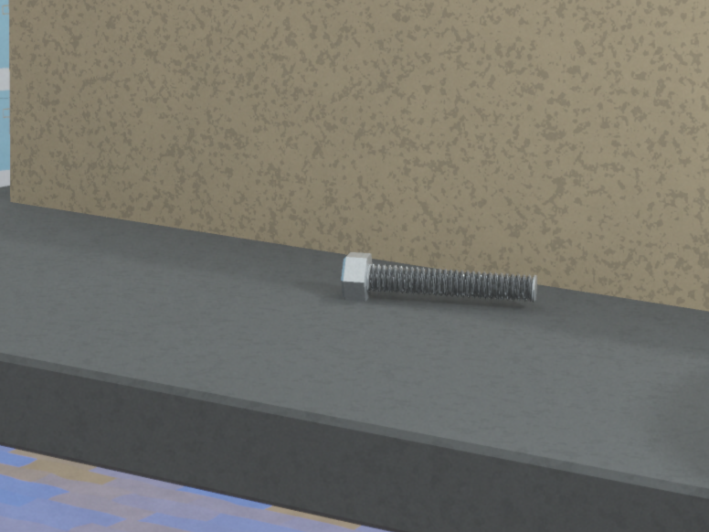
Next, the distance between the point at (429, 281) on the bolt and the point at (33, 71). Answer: roughly 24.8 centimeters
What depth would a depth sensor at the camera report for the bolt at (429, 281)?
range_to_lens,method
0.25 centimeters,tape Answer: 0.25 centimeters can't be right. It looks like about 69.2 centimeters.
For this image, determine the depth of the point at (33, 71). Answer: roughly 85.3 centimeters
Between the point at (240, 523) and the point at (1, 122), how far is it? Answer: roughly 175.3 centimeters
